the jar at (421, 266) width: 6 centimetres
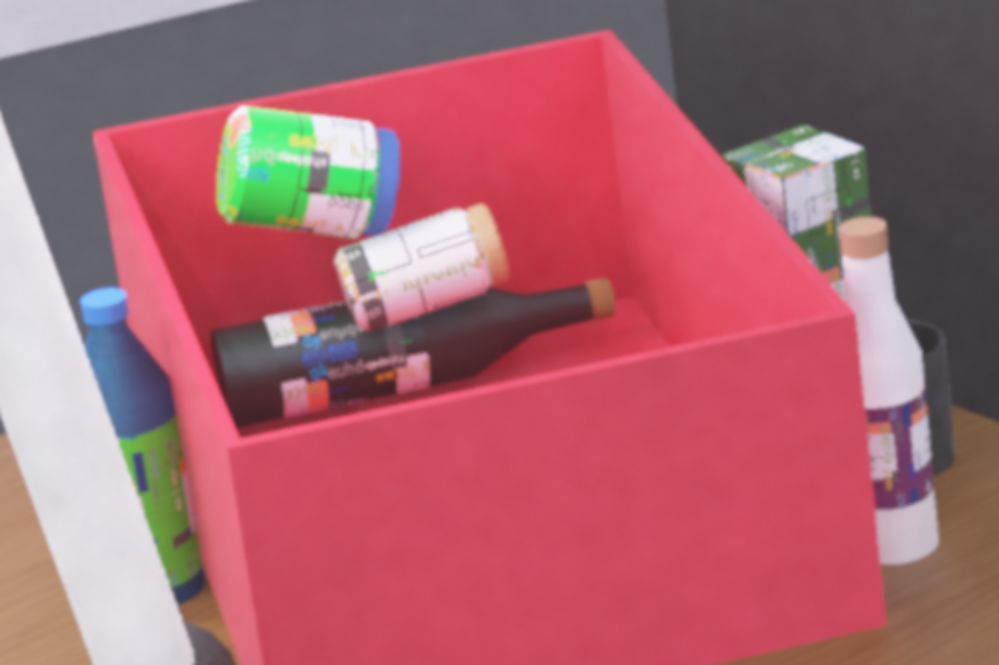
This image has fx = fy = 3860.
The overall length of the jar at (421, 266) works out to 11 centimetres.
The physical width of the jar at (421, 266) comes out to 6 centimetres.
